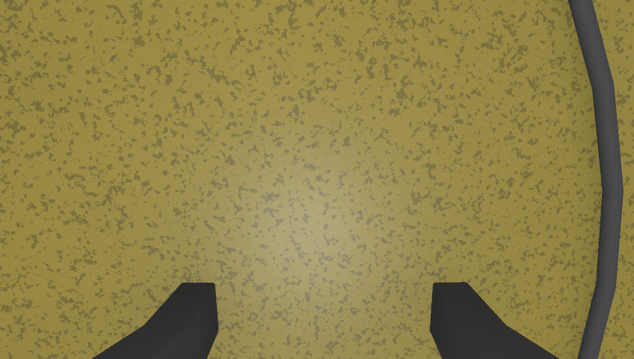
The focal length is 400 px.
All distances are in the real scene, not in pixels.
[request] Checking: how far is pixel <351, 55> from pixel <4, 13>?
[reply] That's roughly 8.1 centimeters.
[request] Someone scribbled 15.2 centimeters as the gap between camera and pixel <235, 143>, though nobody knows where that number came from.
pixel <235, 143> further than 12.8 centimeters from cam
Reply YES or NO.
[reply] NO.
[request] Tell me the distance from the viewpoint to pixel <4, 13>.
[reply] I'd say 9.1 centimeters.
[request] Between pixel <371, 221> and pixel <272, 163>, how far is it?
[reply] Around 3 centimeters, point to point.
